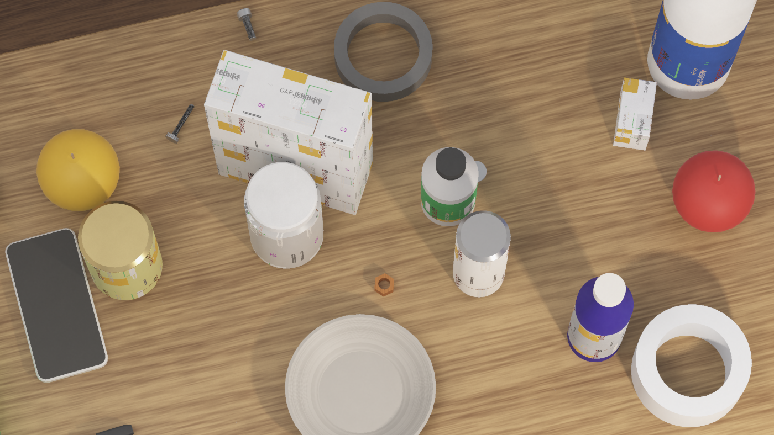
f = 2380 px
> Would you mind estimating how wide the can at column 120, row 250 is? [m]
0.07
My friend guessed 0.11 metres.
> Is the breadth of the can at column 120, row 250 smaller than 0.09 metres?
yes
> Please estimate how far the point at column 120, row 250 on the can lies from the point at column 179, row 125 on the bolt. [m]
0.2
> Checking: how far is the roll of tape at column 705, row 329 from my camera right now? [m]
2.39
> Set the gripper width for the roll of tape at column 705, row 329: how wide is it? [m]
0.11
